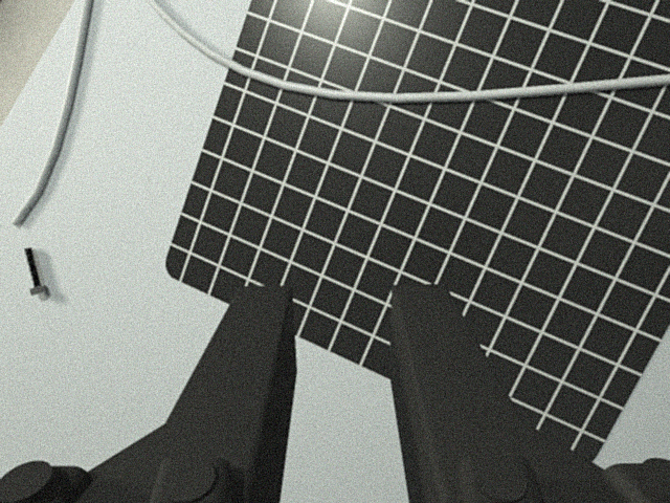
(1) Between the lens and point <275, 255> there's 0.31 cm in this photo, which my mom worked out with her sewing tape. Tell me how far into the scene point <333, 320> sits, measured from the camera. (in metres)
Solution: ~0.303m
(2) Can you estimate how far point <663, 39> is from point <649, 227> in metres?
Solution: ~0.099m
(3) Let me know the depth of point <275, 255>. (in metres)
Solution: 0.31 cm can't be right. It looks like about 0.306m.
